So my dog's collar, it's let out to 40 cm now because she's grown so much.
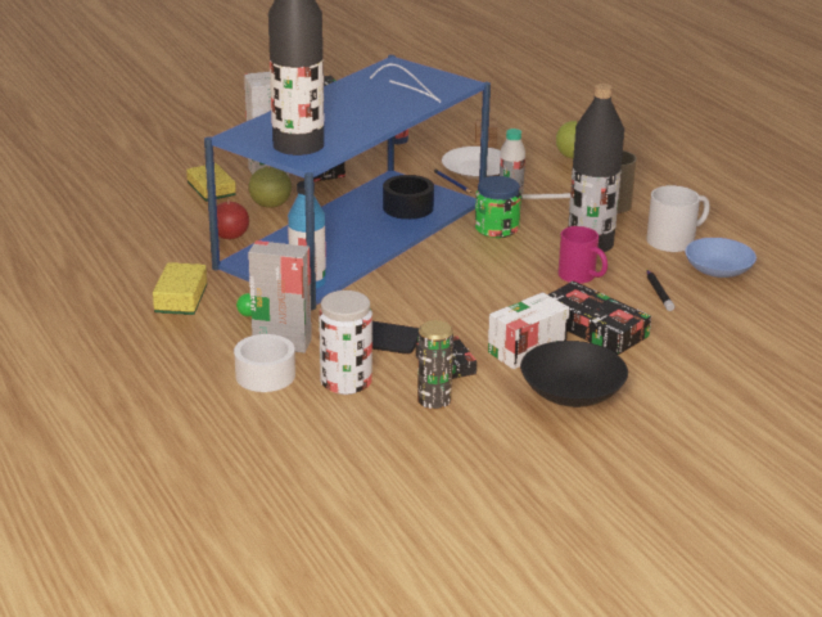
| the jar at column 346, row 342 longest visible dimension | 16 cm |
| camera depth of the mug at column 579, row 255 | 259 cm |
